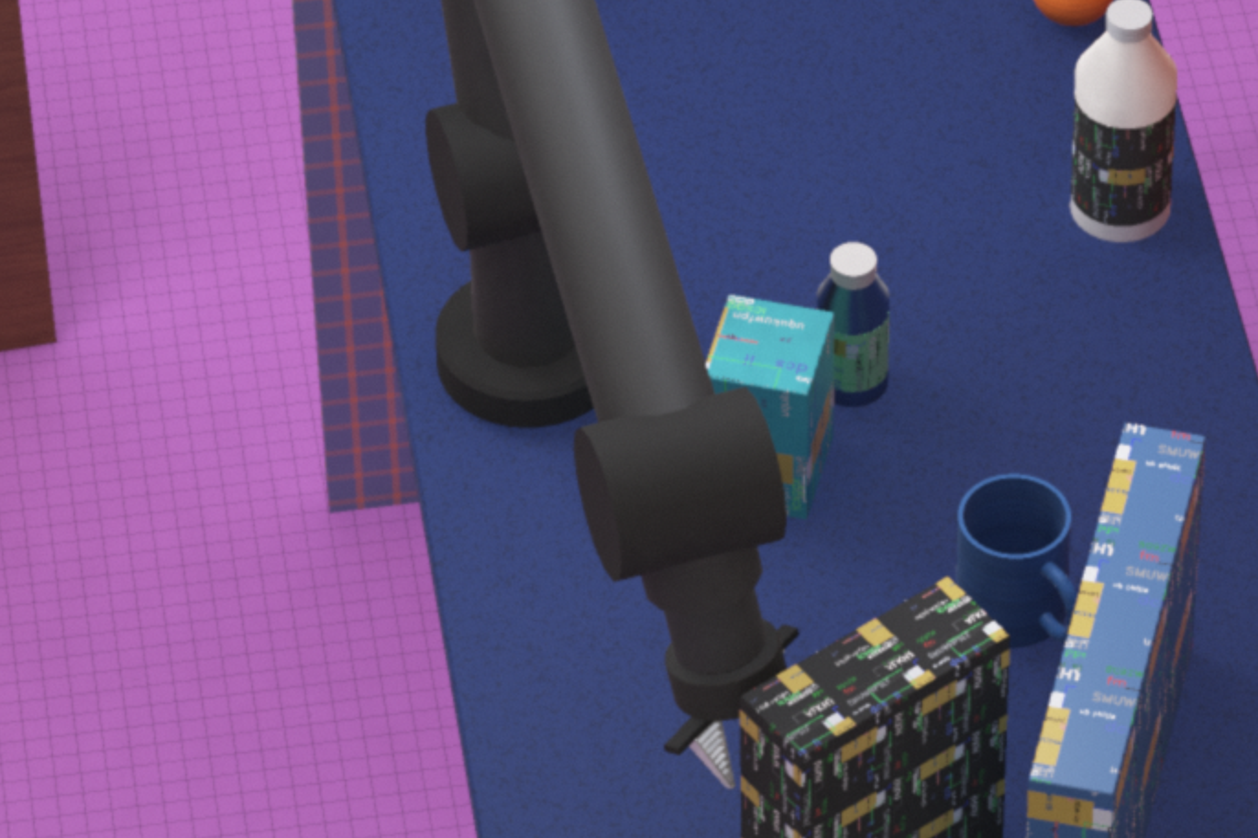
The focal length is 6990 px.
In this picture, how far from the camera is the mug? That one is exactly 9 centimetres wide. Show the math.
Real size ≈ 9.0 cm (from the question)
Opposite edges: (958, 565), (1068, 556)
Apparent size = √((1068 − 958)² + (565 − 556)²) = 110 px
Distance from the camera = focal length × real size ÷ apparent size = 6990 × 9.0 ÷ 110 = 571.9 cm
